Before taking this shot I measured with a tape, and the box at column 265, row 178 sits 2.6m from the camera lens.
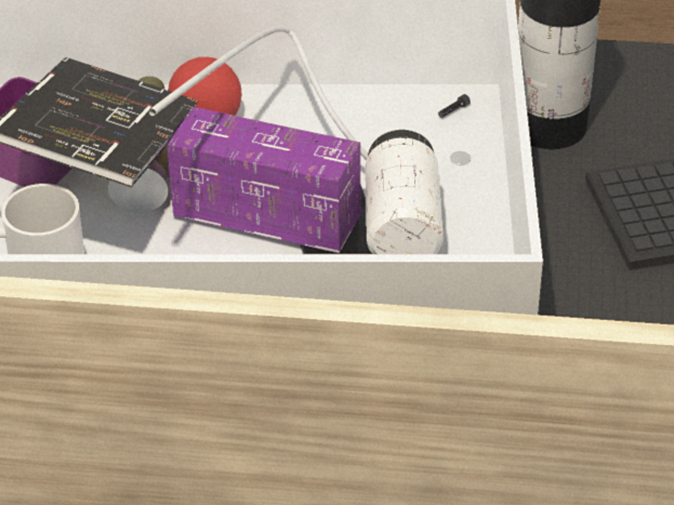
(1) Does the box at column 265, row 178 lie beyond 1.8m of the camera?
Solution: Yes
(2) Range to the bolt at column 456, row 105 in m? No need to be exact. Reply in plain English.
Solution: The bolt at column 456, row 105 is at a depth of 2.9m.
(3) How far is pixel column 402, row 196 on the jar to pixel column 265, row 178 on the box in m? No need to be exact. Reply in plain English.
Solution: From pixel column 402, row 196 on the jar to pixel column 265, row 178 on the box it is 0.2m.
